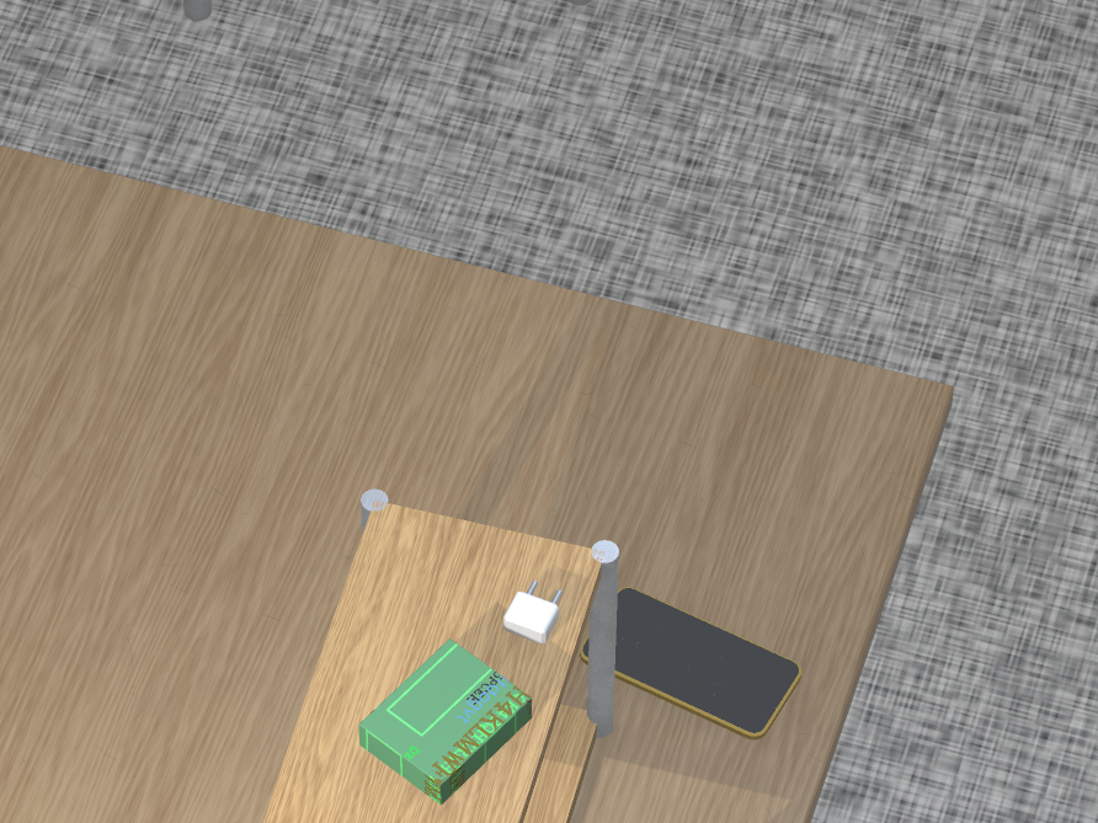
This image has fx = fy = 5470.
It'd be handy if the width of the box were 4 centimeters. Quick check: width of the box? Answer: 10 centimeters
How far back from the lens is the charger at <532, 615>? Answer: 383 centimeters
